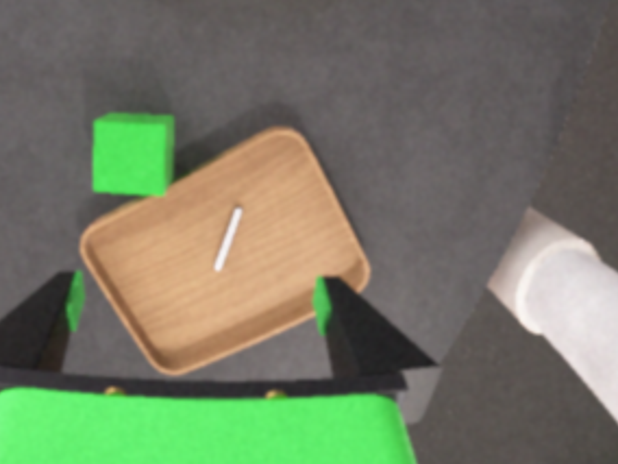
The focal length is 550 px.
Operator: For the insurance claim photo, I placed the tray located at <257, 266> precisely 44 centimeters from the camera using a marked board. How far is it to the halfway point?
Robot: 22 centimeters
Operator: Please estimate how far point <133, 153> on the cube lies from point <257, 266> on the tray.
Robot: 13.9 centimeters
